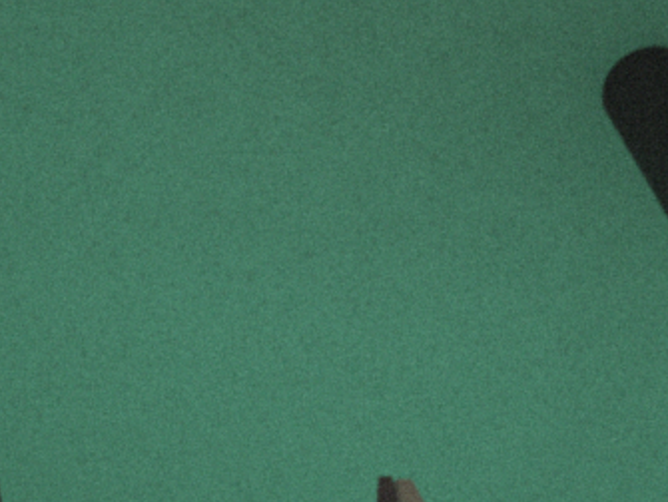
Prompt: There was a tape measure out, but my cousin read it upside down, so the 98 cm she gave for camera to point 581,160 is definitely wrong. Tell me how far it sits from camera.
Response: 112.8 cm.

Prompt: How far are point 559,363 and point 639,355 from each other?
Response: 8.6 cm.

